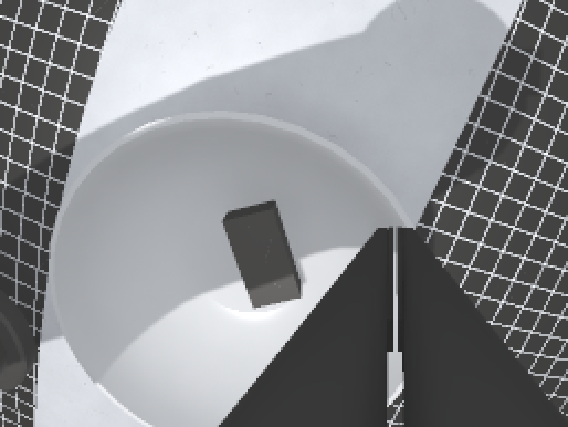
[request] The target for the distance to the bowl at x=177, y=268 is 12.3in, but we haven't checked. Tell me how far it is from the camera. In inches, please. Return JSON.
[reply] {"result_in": 11.8}
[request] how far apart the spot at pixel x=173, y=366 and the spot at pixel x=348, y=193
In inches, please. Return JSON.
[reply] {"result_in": 6}
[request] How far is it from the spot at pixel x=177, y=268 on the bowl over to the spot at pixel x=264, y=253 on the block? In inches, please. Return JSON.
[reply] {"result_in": 2.4}
